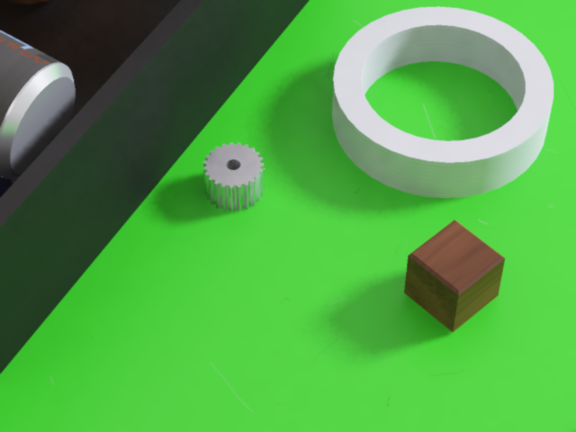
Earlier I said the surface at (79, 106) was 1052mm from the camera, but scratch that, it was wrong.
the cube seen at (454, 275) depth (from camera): 590mm
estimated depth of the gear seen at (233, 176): 640mm
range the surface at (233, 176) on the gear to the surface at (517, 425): 166mm
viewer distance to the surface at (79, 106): 686mm
